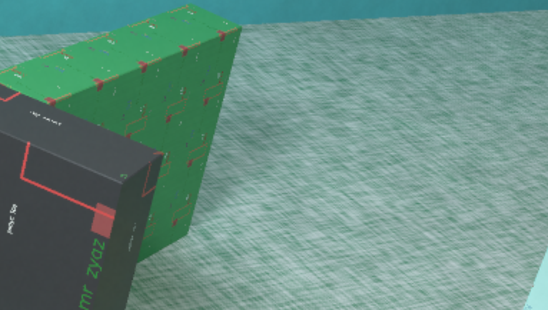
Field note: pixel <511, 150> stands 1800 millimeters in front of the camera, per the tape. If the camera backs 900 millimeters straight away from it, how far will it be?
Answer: 2700 millimeters
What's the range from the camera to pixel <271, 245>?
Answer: 1458 millimeters
